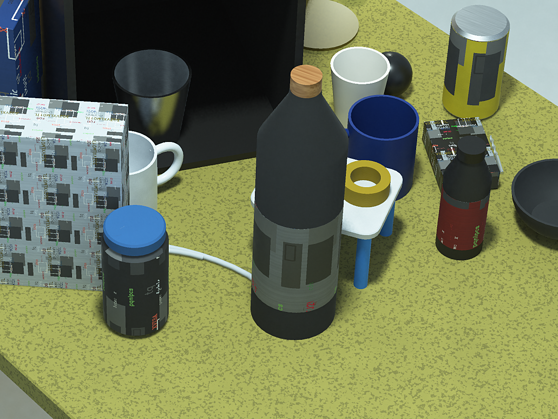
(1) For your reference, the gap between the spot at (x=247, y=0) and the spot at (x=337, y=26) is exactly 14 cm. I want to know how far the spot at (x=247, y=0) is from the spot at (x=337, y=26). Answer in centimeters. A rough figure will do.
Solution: 14 cm.
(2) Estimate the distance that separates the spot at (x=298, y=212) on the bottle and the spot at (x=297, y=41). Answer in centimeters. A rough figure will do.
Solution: Approx. 27 cm.
